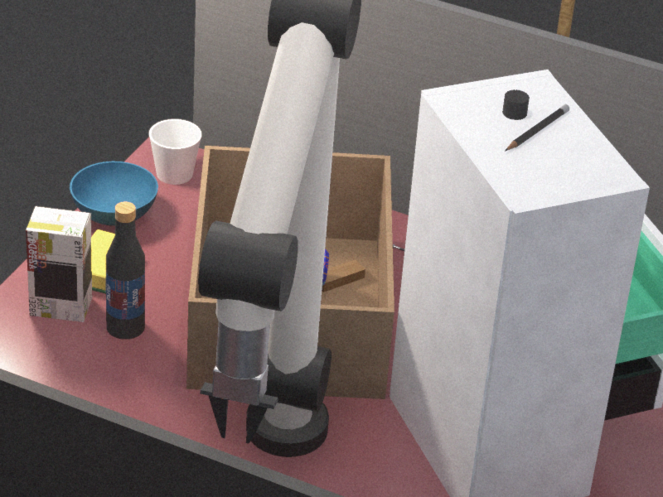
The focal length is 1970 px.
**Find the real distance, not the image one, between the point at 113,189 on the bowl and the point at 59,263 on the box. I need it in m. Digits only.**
0.35

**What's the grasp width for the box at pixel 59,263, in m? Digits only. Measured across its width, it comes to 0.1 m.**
0.1

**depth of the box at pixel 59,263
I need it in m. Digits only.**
3.05

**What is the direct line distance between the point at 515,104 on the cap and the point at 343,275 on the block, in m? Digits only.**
0.67

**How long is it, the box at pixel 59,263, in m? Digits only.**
0.18

